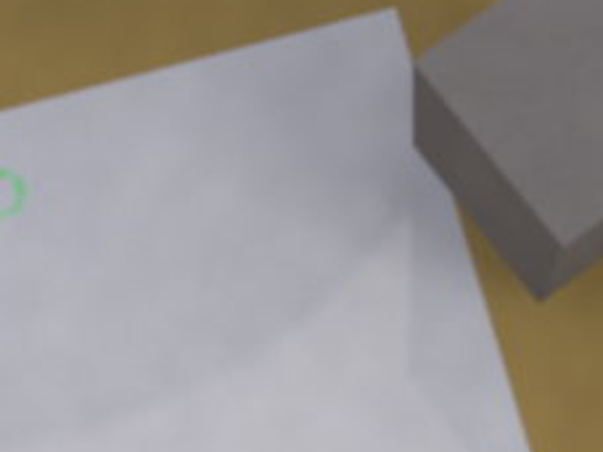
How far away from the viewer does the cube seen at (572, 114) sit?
It's about 140mm away.

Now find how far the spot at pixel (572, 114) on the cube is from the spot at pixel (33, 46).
They're about 84mm apart.

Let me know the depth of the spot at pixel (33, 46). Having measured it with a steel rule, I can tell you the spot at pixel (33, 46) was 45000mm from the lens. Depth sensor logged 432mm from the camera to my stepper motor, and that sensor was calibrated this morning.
That 45000mm doesn't fit this picture. I'd estimate 182mm.

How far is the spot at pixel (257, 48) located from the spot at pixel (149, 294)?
40mm or so.

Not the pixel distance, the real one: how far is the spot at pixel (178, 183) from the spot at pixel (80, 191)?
It comes to 14mm.

